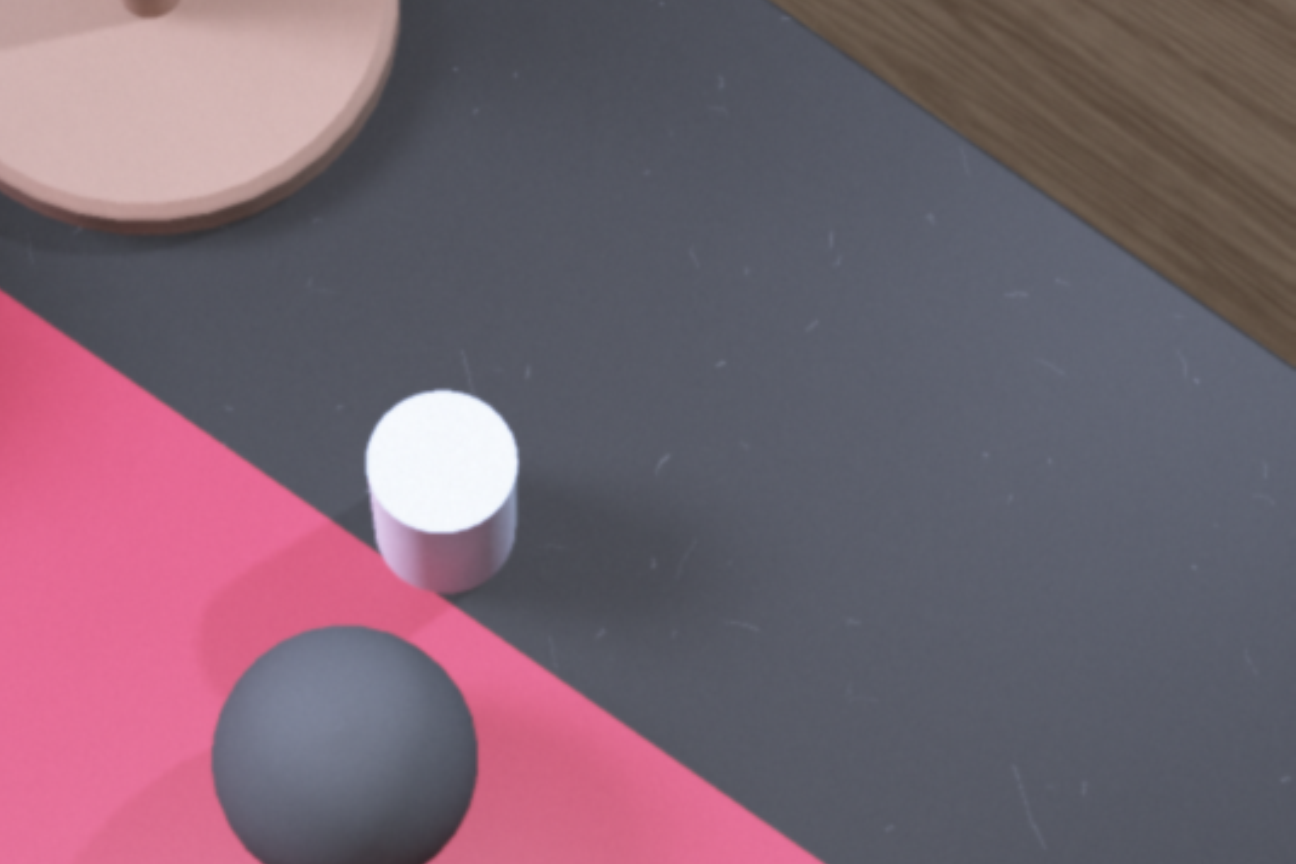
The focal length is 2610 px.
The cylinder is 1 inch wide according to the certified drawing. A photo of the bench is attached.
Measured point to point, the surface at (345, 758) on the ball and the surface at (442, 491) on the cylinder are 2.1 inches apart.
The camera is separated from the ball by 16.9 inches.
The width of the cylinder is 1 inch.
